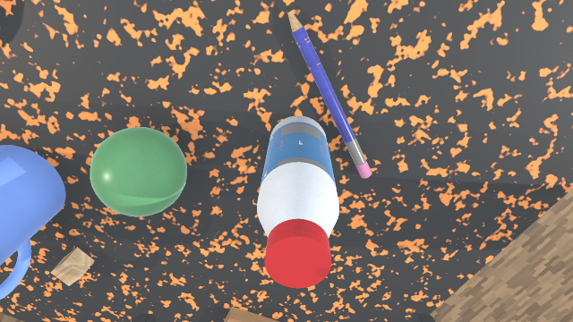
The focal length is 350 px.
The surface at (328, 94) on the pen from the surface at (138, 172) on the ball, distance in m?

0.142 m

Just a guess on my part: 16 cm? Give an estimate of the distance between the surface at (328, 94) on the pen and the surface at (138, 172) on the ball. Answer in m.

0.142 m

